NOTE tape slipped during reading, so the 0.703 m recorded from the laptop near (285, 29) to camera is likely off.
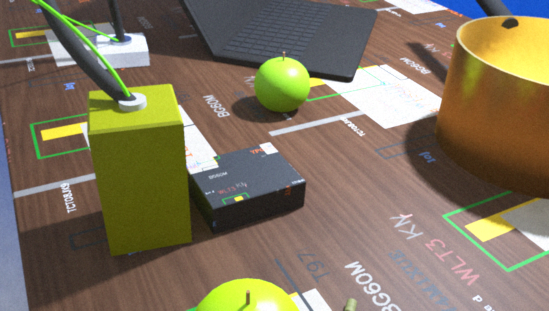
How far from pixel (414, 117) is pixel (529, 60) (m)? approx. 0.154 m
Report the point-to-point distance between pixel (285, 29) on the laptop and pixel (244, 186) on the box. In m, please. approx. 0.438 m
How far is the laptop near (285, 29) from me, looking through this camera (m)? approx. 0.799 m
